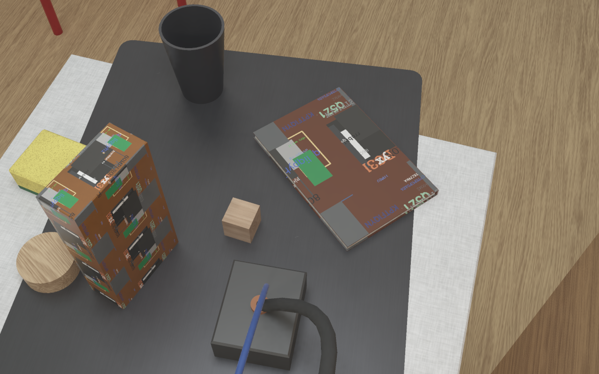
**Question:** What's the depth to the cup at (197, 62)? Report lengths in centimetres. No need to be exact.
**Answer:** 74 cm

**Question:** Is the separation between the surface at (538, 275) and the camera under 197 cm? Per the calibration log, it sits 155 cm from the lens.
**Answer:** yes

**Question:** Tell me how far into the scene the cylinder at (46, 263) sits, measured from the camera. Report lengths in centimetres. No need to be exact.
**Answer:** 66 cm

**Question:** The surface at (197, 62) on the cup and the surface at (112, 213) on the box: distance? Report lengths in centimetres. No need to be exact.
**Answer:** 25 cm

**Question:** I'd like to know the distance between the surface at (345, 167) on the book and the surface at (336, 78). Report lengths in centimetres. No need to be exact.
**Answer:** 14 cm

